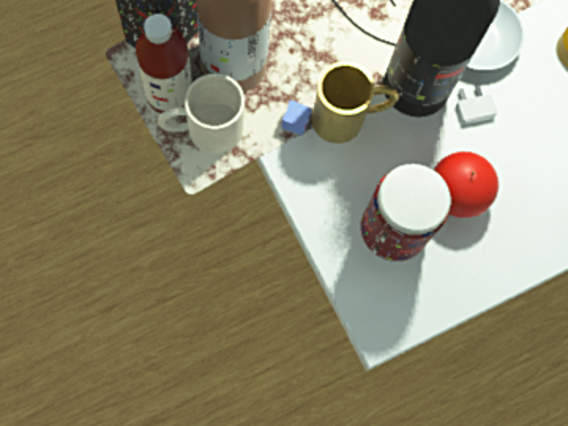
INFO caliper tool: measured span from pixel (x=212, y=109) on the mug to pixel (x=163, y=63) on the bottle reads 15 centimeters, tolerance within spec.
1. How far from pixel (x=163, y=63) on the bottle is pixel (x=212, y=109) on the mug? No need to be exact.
In the real scene, pixel (x=212, y=109) on the mug and pixel (x=163, y=63) on the bottle are separated by 15 centimeters, point to point.
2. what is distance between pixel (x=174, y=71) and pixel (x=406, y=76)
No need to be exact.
The direct distance between pixel (x=174, y=71) and pixel (x=406, y=76) works out to 28 centimeters.
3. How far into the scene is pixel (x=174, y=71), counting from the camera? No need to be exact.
The distance between the lens and pixel (x=174, y=71) is 103 centimeters.
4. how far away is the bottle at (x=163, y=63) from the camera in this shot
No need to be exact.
Along the camera's viewing axis, the bottle at (x=163, y=63) is 101 centimeters out.
